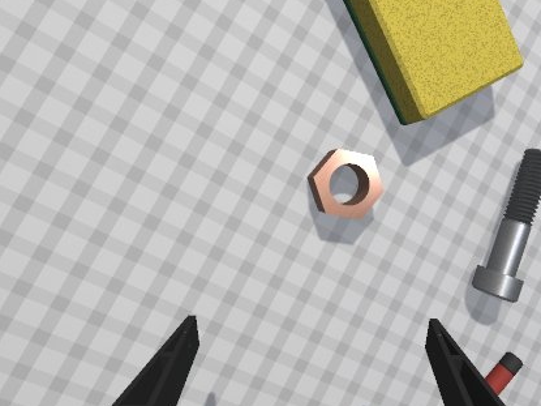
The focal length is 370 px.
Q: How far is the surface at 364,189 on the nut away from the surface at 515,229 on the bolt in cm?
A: approx. 8.9 cm
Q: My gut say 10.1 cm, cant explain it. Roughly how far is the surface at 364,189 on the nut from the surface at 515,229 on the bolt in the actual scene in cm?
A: approx. 8.9 cm
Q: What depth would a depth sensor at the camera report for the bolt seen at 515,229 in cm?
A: approx. 18.5 cm
